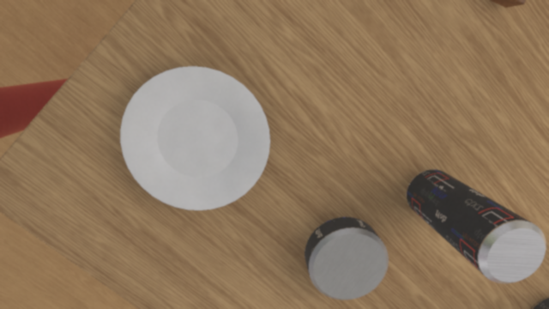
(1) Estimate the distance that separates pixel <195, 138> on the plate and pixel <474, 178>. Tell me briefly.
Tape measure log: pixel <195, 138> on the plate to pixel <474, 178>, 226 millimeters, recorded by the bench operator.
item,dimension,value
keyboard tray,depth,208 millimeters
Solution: Straight line: 226 millimeters.
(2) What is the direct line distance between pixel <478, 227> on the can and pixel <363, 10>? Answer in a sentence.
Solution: It comes to 160 millimeters.
